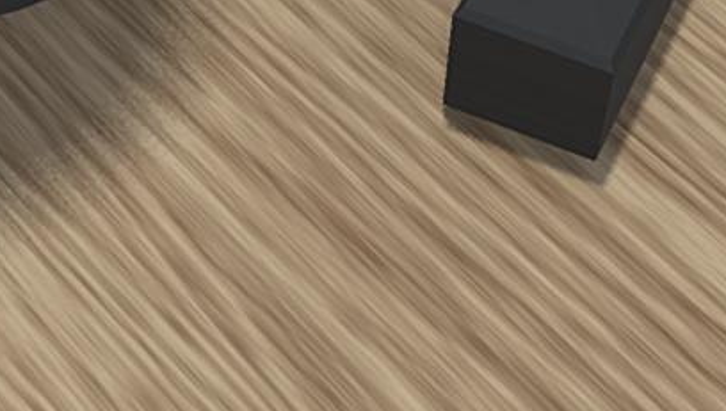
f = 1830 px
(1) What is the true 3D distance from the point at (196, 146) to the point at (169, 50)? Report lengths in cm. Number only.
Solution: 2.1
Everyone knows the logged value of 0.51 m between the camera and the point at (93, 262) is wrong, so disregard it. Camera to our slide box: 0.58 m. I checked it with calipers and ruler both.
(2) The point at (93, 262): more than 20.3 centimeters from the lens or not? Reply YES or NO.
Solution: YES
